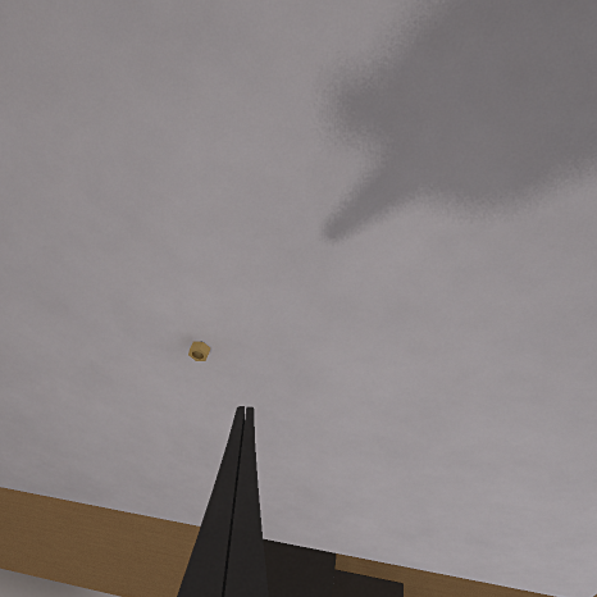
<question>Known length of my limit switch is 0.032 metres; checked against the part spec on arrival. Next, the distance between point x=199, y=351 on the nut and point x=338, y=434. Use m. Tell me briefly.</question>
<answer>The Euclidean distance from point x=199, y=351 on the nut to point x=338, y=434 measures 0.131 m.</answer>
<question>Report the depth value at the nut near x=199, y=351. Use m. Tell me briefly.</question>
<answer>The nut near x=199, y=351 is at a depth of 0.307 m.</answer>
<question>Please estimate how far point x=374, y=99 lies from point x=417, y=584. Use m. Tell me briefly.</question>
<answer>The straight-line distance between point x=374, y=99 and point x=417, y=584 is 2.879 m.</answer>
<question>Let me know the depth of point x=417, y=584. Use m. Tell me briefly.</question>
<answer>Point x=417, y=584 is at a depth of 2.503 m.</answer>
